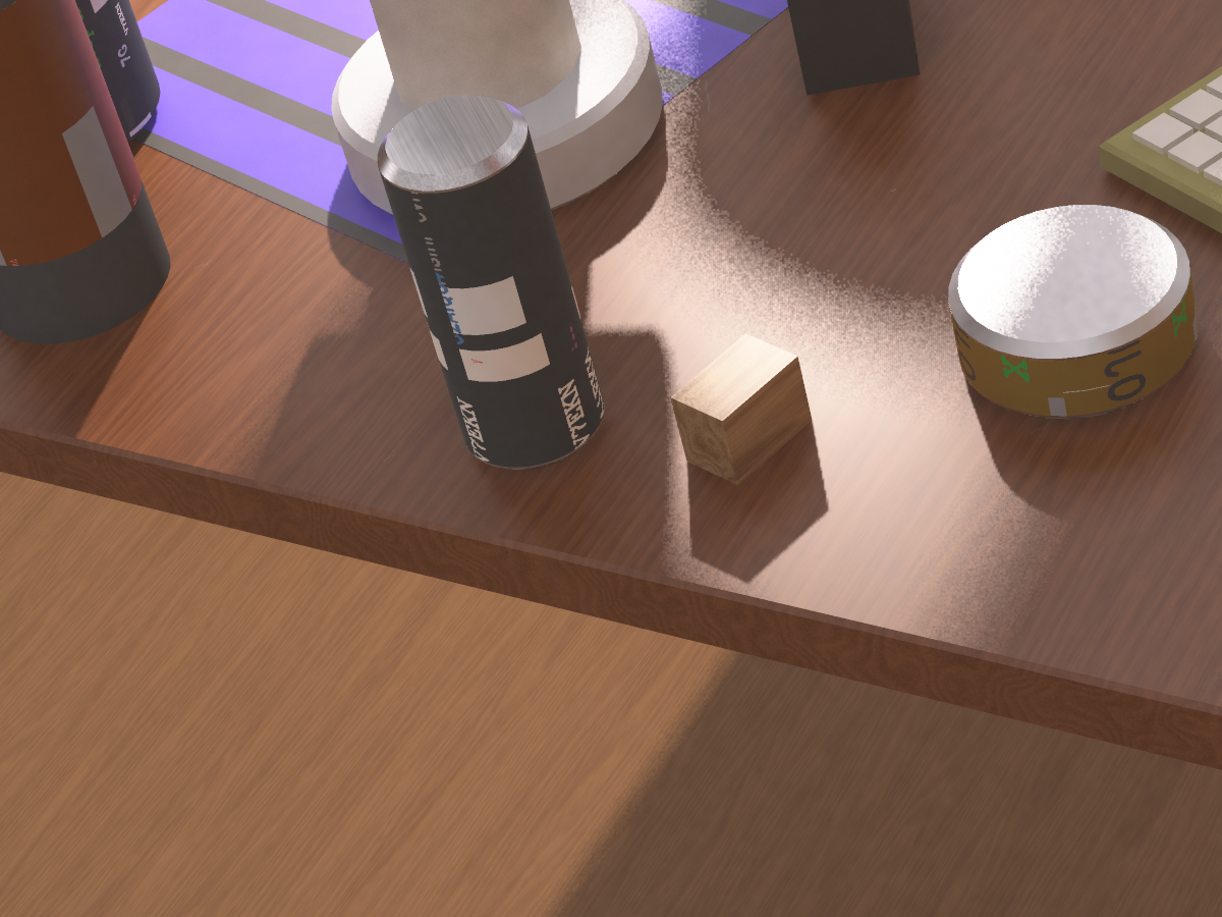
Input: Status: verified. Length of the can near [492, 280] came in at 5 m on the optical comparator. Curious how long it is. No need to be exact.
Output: It looks closer to 5 inches, so I'd double-check that 5 m.
